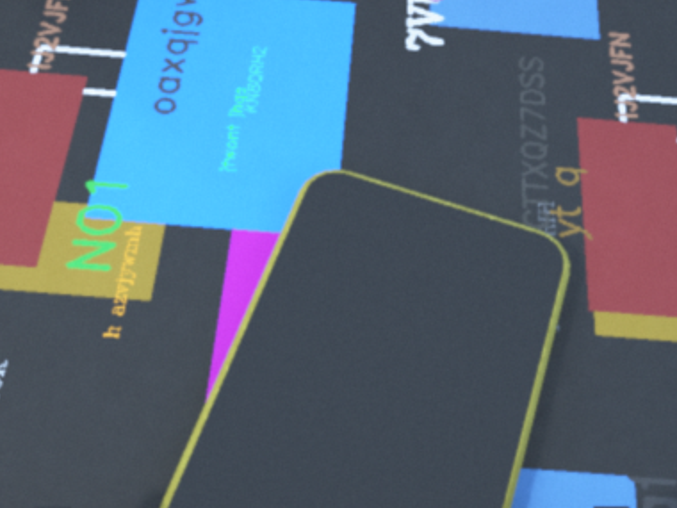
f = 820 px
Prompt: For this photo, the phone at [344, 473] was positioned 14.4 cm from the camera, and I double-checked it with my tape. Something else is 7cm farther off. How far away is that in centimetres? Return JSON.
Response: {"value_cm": 21.4}

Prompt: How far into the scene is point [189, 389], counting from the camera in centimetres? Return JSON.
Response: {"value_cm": 15.8}

